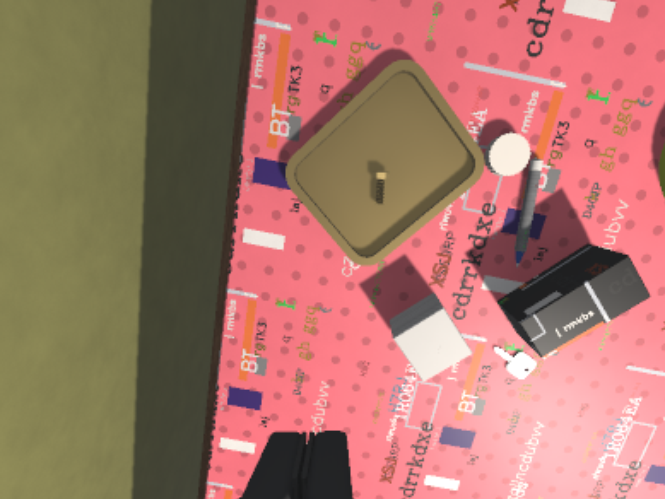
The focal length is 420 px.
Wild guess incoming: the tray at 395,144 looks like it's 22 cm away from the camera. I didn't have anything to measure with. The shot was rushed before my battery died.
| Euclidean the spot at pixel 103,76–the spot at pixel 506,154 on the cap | 46 cm |
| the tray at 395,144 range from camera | 37 cm |
